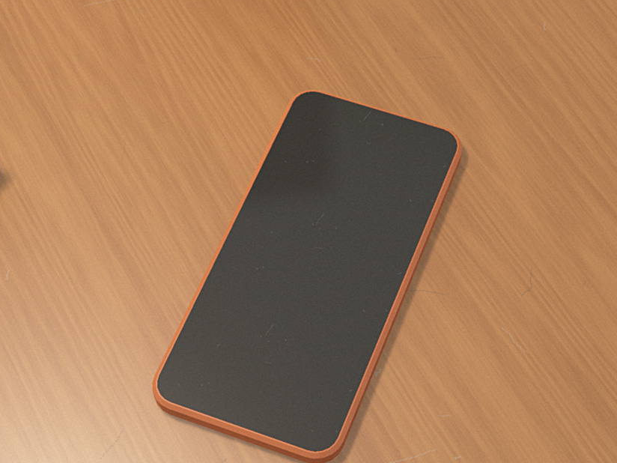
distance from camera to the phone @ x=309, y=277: 55.6 cm.
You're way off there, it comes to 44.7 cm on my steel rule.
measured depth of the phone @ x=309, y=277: 44.7 cm.
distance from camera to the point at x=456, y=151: 47 cm.
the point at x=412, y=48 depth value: 50.1 cm.
